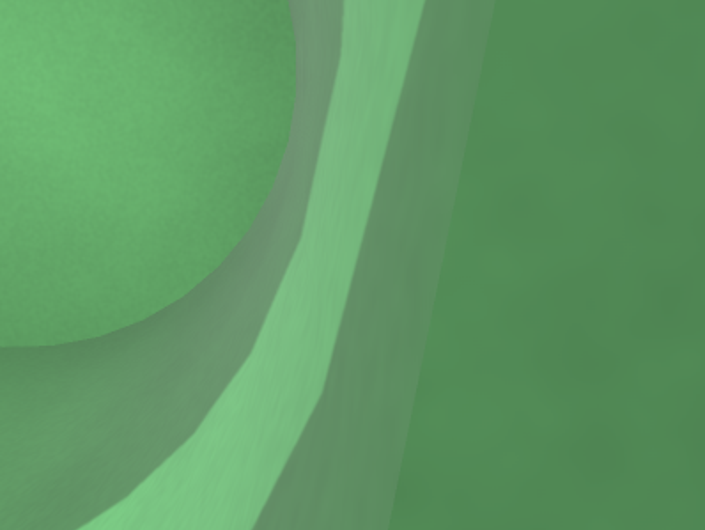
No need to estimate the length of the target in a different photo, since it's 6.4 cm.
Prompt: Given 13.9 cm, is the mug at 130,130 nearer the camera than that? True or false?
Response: True.

